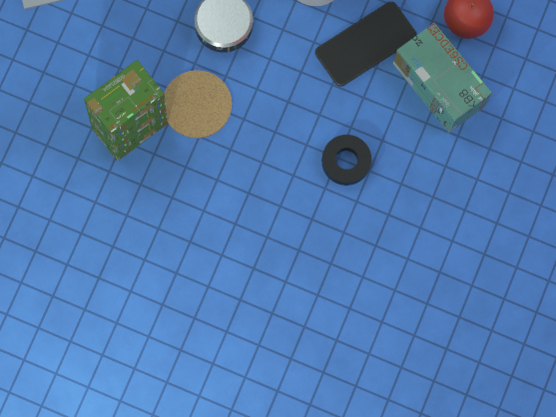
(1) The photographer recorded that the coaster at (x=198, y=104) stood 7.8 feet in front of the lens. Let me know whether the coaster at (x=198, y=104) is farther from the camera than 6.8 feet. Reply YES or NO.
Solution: YES.
